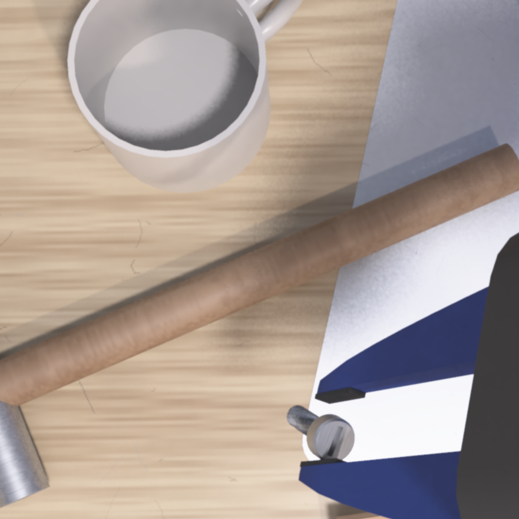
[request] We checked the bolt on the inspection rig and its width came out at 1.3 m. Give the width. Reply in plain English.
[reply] I think there's been a mix-up: it looks like 1.3 cm, not 1.3 m.
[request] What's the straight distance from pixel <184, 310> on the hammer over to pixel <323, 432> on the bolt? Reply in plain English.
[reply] Straight line: 20.9 cm.
